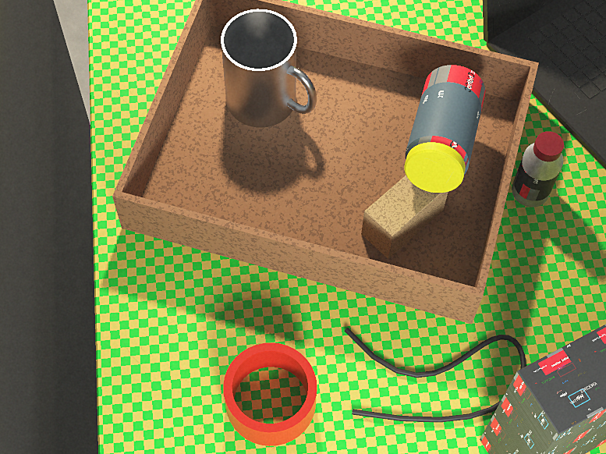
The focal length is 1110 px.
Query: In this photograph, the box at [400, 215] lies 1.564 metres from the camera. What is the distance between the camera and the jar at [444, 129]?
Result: 1.529 metres
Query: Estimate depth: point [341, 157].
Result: 1.694 metres
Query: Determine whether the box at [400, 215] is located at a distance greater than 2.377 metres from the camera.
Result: Nope
